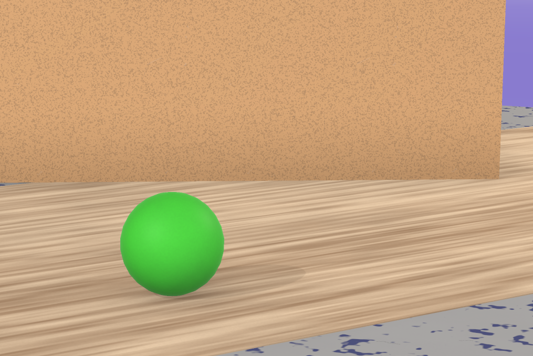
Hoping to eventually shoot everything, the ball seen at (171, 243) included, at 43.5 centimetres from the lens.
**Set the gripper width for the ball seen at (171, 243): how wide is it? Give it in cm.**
About 3.9 centimeters

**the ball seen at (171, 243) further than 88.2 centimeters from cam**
No

